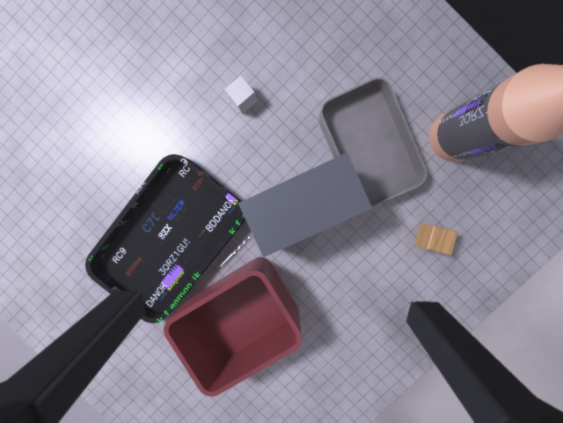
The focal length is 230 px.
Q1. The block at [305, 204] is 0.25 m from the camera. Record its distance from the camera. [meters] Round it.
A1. From what you told me, 0.25 m.

